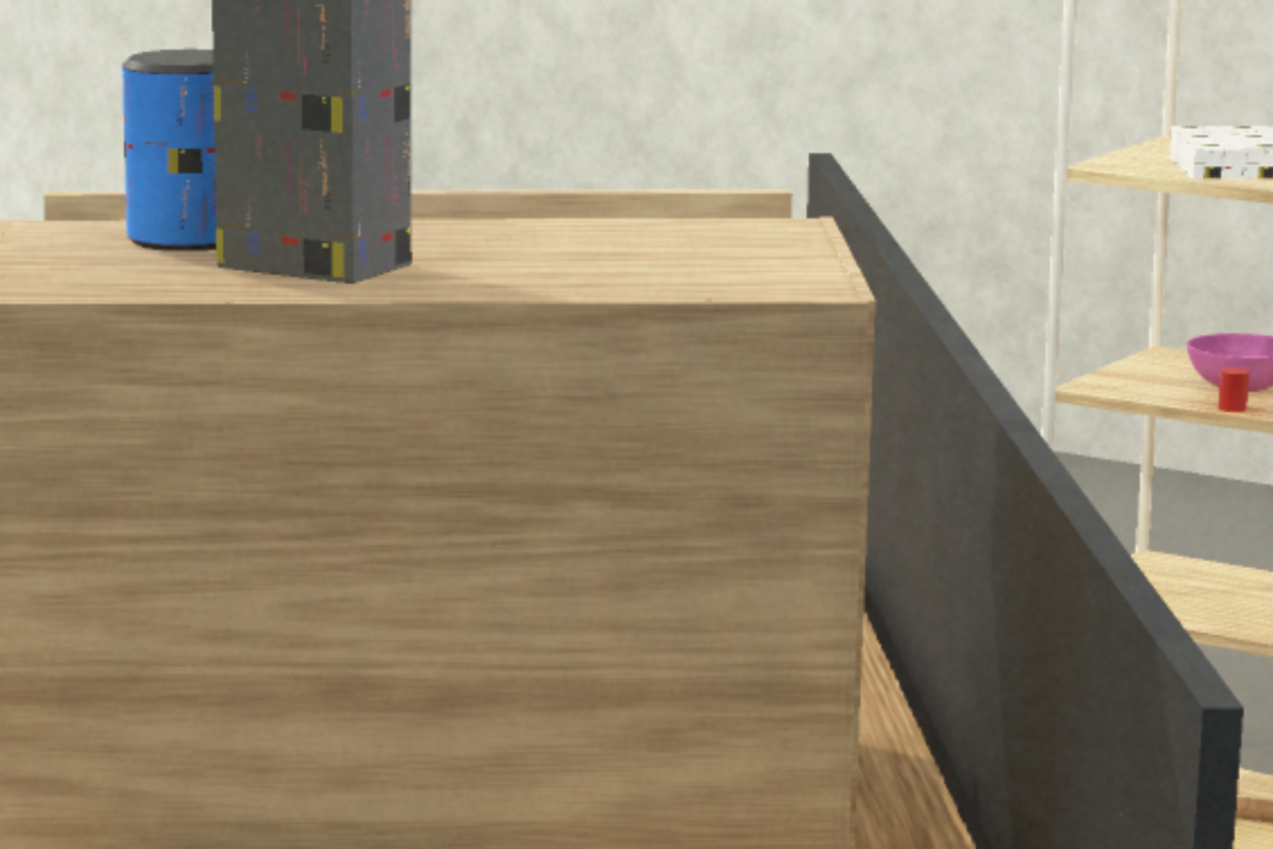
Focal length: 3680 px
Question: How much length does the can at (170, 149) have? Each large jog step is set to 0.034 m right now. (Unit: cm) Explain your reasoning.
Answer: Distance ≈ 216.0 cm
Edge pixels: (167, 50), (171, 250)
Span in the image = √((171 - 167)² + (250 - 50)²) = 200 px
Real span = distance · span in the image / focal length = 216.0 · 200 / 3680 = 11.7 cm
